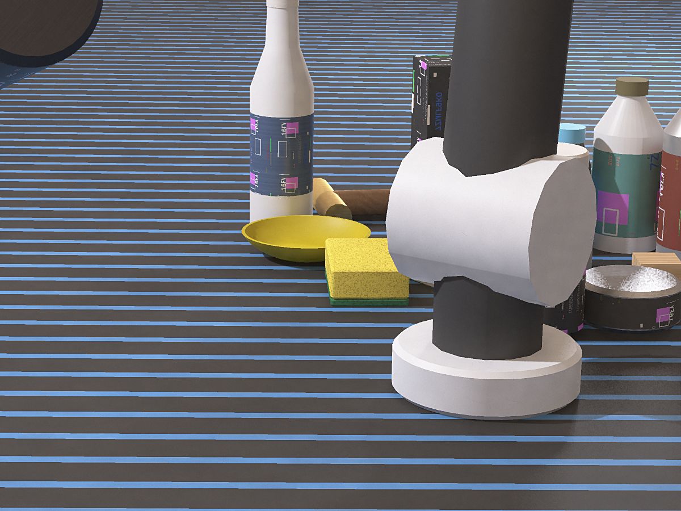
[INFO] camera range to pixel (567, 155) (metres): 1.36
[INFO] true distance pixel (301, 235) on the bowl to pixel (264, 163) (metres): 0.08
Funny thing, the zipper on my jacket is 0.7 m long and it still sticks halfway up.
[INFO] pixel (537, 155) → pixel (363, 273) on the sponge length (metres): 0.29
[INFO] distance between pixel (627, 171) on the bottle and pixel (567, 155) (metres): 0.28
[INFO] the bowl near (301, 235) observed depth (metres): 1.66
